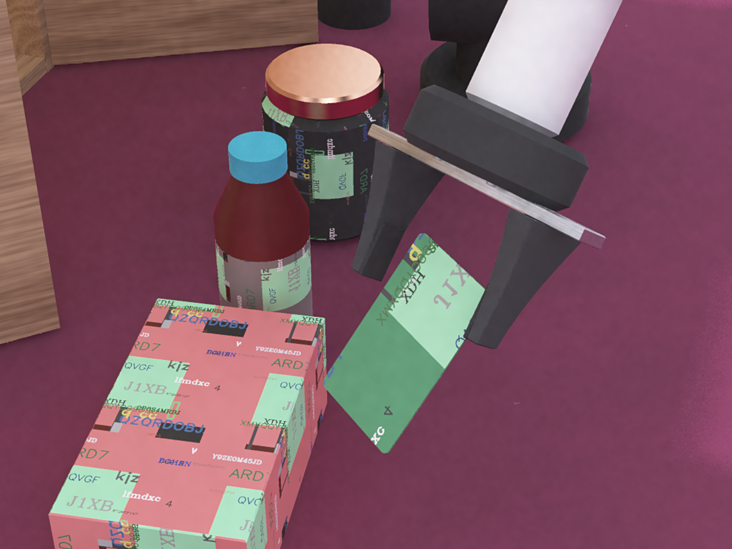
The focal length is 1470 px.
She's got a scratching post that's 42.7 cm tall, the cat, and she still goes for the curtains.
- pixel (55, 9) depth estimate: 107.4 cm
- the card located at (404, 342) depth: 65 cm
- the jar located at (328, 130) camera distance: 86.6 cm
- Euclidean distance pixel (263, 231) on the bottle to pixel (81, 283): 17.7 cm
